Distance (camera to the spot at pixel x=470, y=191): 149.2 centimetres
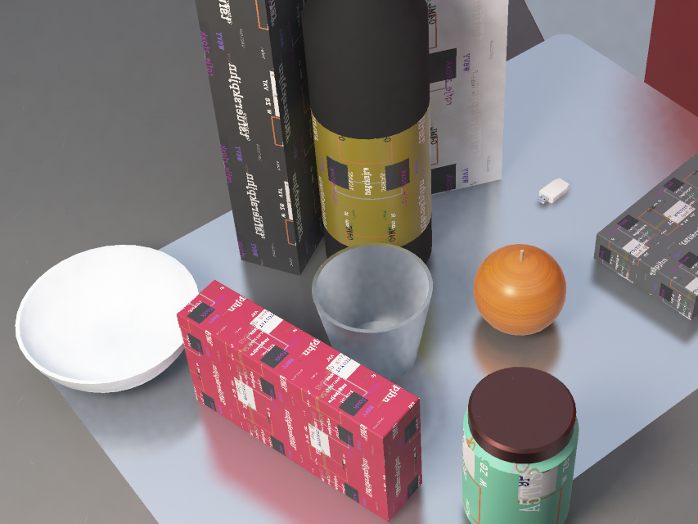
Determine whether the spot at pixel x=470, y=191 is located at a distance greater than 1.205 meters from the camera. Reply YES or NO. YES
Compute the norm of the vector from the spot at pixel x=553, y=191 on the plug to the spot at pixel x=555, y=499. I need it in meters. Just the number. 0.465
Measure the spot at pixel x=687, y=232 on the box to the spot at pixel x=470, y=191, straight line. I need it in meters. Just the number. 0.262
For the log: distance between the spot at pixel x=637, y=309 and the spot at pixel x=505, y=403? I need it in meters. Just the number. 0.324
